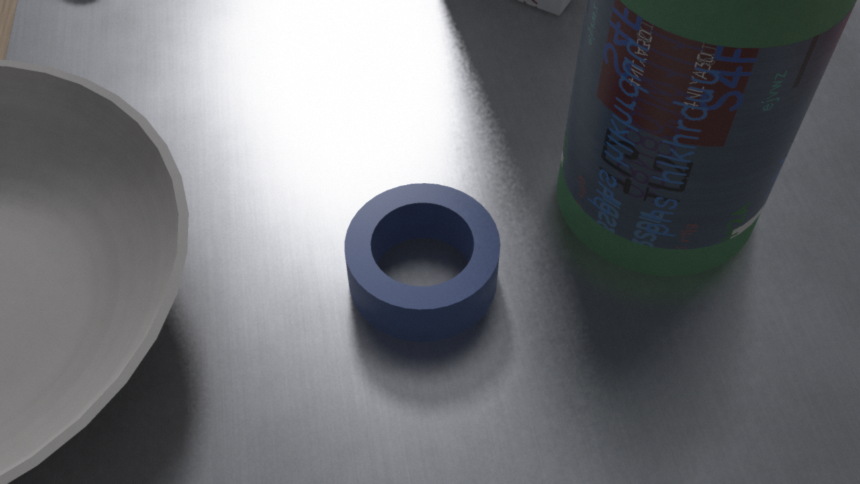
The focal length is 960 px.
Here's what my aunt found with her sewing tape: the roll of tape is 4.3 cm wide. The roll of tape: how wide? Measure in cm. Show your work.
Real size ~ 4.3 cm (as stated)
No estimate is needed, so the answer is 4.3 cm.
